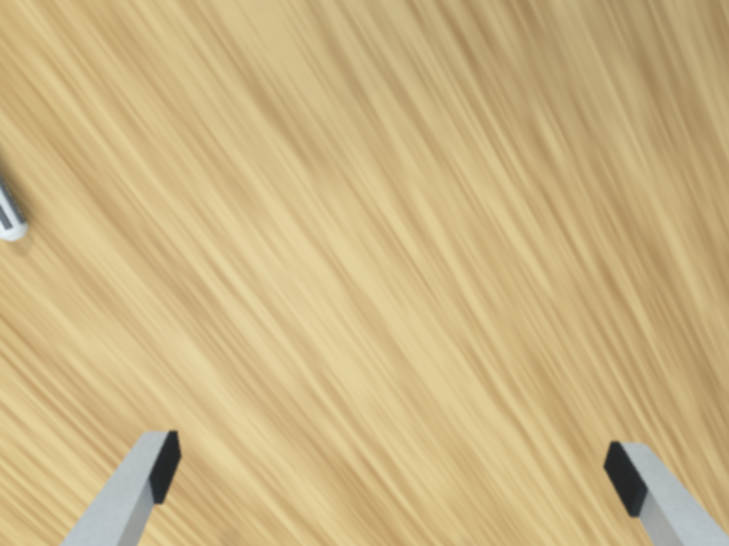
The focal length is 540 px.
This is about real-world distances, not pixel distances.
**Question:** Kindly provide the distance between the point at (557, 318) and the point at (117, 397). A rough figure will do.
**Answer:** 21 cm

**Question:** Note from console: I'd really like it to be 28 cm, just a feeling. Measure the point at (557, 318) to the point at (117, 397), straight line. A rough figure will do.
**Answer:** 21 cm

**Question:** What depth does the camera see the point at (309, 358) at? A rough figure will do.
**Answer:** 26 cm

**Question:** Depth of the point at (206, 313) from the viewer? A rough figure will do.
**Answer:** 25 cm

